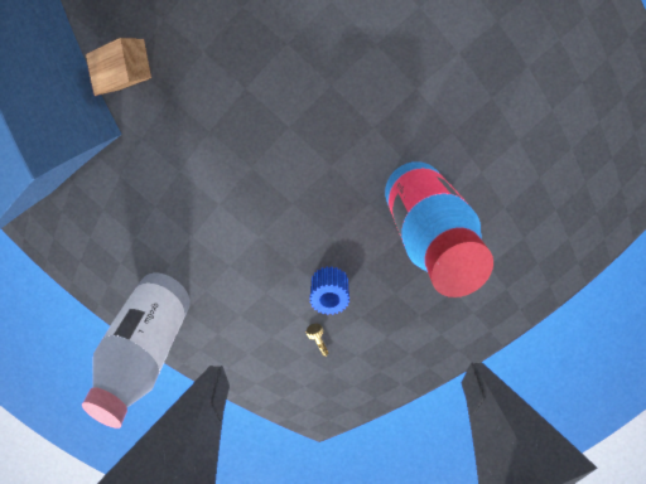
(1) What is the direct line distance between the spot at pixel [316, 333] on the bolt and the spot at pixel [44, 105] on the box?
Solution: 261 millimeters
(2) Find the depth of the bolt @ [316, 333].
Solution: 270 millimeters
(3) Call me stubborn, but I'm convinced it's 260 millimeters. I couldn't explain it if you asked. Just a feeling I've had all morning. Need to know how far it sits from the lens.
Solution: 270 millimeters
